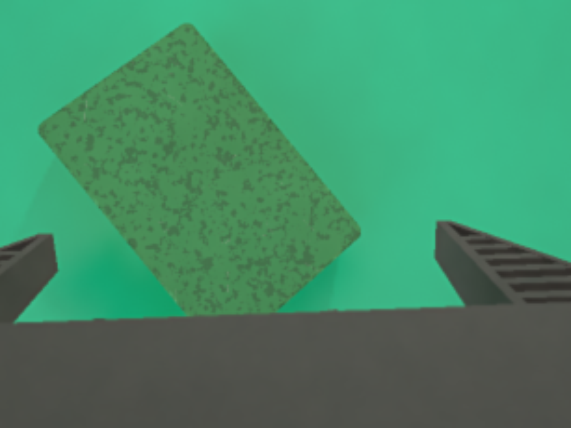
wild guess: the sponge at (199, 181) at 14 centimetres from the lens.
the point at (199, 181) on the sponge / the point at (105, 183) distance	3 centimetres
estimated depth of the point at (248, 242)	17 centimetres
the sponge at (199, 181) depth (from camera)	17 centimetres
